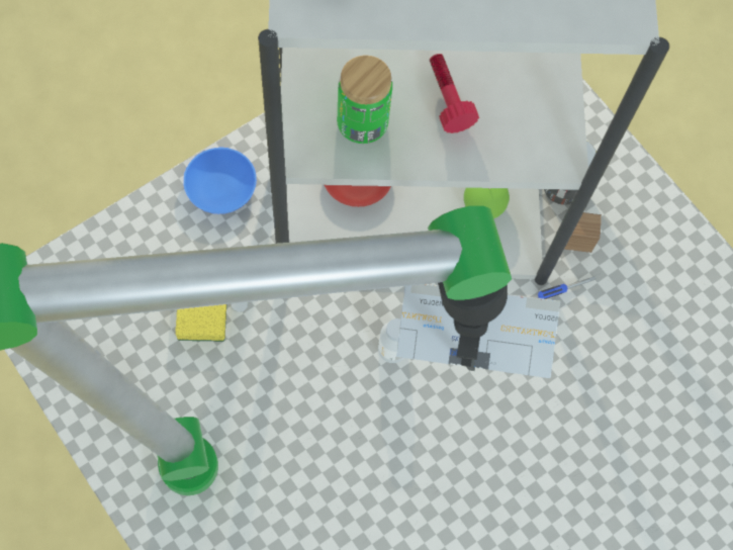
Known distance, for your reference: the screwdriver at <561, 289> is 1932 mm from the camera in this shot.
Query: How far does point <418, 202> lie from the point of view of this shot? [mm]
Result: 1975
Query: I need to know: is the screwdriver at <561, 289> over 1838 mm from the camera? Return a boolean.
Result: True
